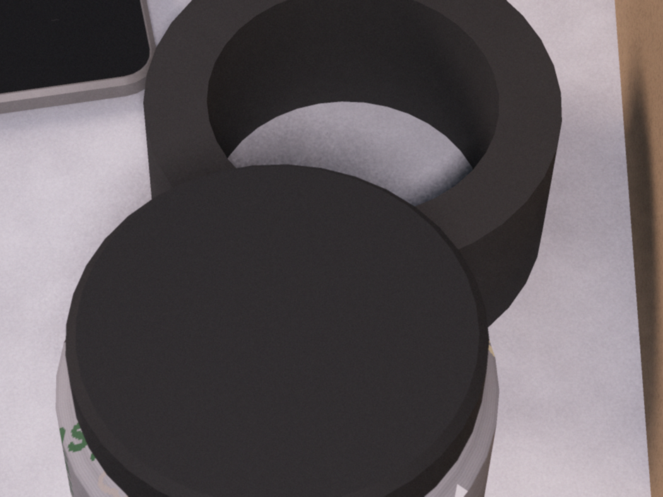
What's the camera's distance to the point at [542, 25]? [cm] 61.3cm
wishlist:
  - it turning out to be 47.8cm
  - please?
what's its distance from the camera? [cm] 61.3cm
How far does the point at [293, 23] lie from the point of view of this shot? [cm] 56.1cm
